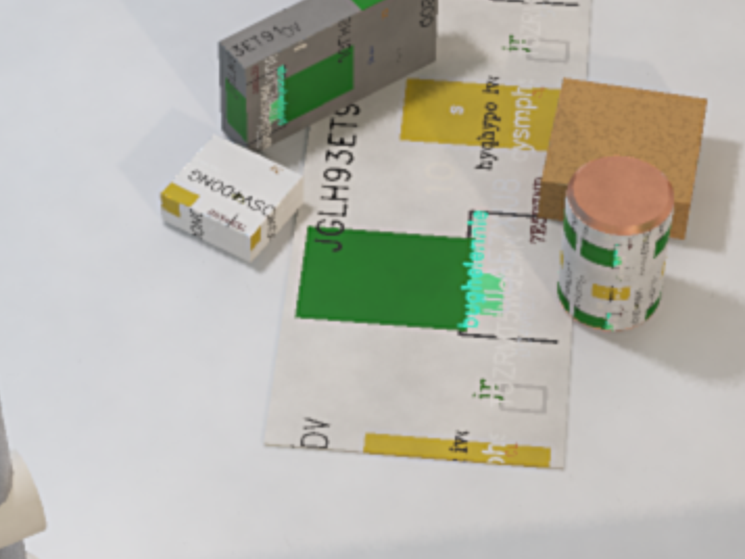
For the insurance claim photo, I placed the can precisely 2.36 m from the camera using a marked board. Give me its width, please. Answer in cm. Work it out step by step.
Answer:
Distance ≈ 236.0 cm (given)
Edges: (562, 238), (665, 248)
Size in pixels = sqrt((665 - 562)^2 + (248 - 238)^2) = 103 px
Focal length ≈ 2770 px
Actual size = distance * size in pixels / focal length = 236.0 * 103 / 2770 = 8.8 cm
